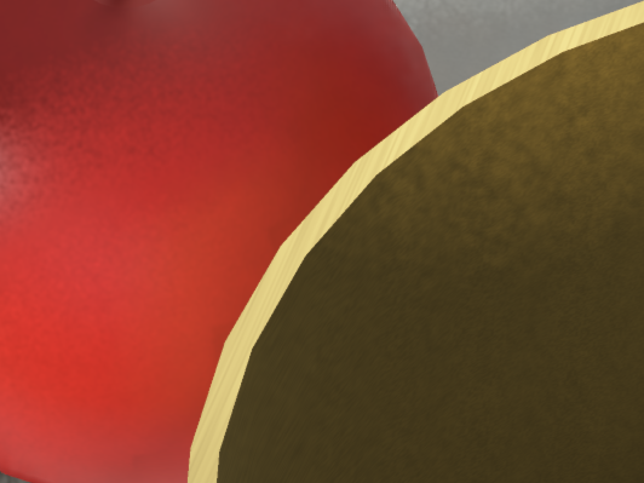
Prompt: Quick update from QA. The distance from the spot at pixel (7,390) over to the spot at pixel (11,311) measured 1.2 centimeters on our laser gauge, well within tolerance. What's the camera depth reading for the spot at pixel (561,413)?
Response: 50.1 centimeters.

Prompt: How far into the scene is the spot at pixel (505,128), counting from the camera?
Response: 45.5 centimeters.

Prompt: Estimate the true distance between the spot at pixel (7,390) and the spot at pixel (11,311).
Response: 1.2 centimeters.

